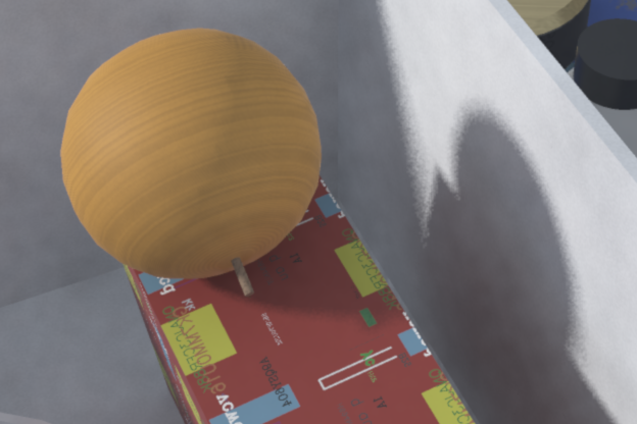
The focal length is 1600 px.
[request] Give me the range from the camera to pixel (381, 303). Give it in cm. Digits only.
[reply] 43
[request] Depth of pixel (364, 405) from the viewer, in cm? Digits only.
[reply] 41
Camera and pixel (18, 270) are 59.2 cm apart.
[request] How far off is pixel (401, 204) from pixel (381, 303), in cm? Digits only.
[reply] 11.8
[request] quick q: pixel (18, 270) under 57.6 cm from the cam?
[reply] Nope.
